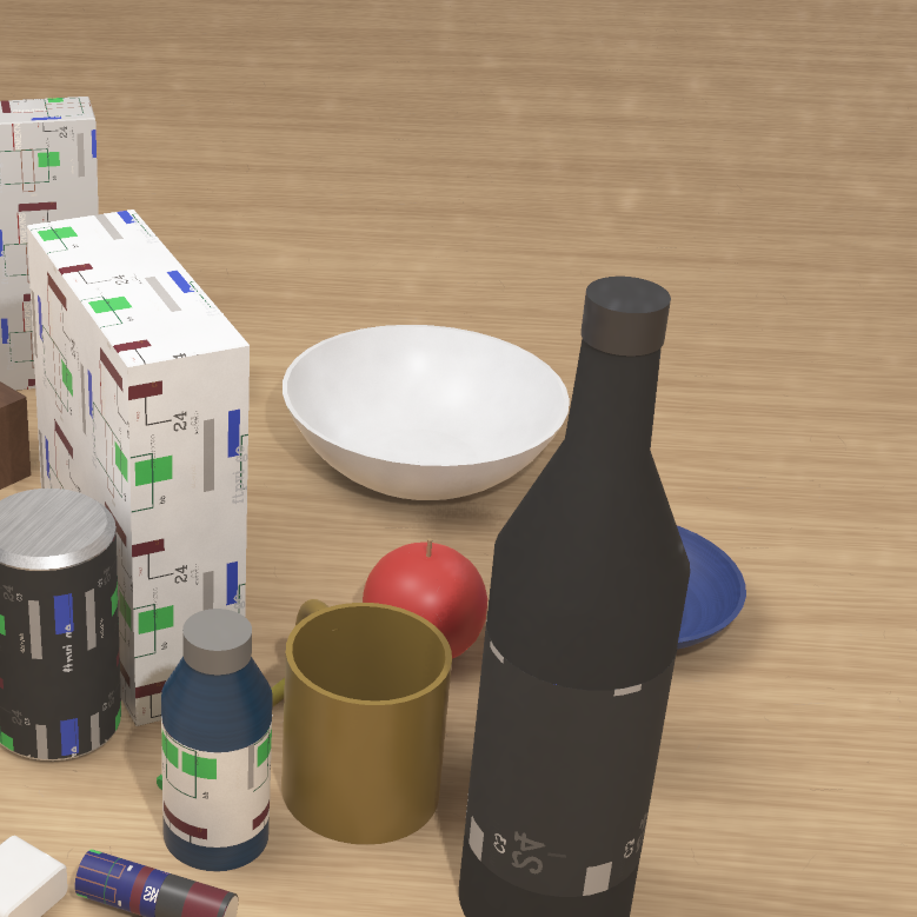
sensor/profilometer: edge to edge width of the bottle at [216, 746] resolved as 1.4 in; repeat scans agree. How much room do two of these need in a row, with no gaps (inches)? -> 2.8 in.
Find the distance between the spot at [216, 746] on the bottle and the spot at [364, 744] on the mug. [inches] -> Roughly 2 in.
